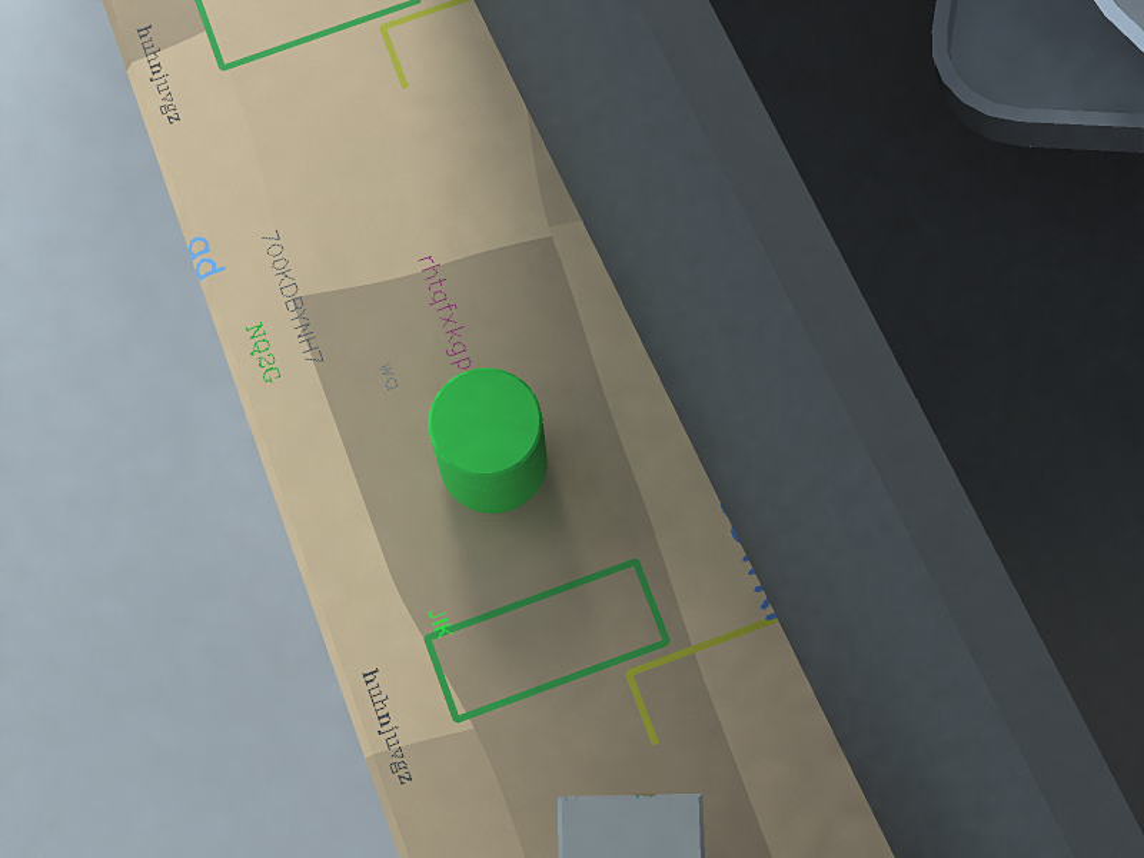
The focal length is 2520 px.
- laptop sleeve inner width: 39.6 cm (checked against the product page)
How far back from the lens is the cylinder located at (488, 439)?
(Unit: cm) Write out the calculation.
Real size: about 2.3 cm
Edge pixels: (434, 451), (542, 430)
Apparent size = sqrt((542 - 434)^2 + (451 - 430)^2) = 110 px
Distance = focal length * real size / apparent size = 2520 * 2.3 / 110 = 52.7 cm
